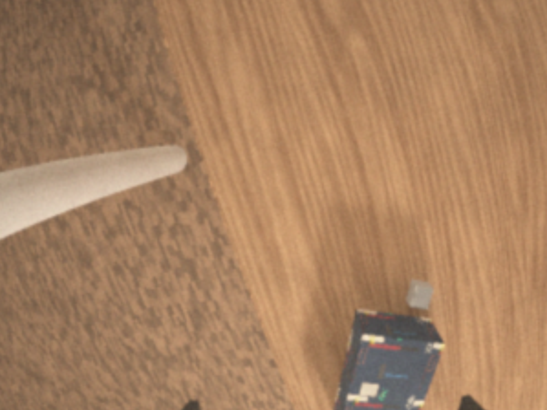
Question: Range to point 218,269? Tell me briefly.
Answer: Depth: 126.9 cm.

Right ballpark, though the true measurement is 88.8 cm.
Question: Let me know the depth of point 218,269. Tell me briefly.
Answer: The depth is 88.8 cm.

